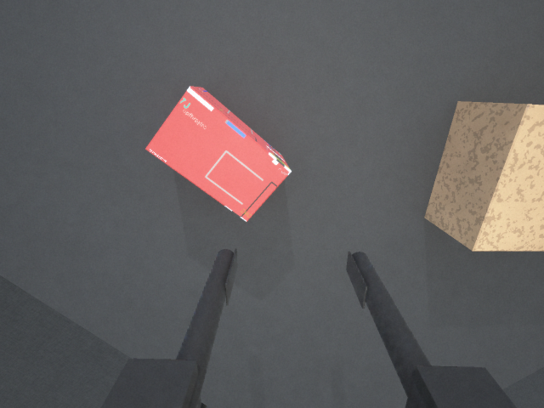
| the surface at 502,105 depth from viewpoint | 17 centimetres. |
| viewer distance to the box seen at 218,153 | 15.6 centimetres. |
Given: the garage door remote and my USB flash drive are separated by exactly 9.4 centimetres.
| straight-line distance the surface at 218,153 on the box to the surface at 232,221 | 8.2 centimetres. |
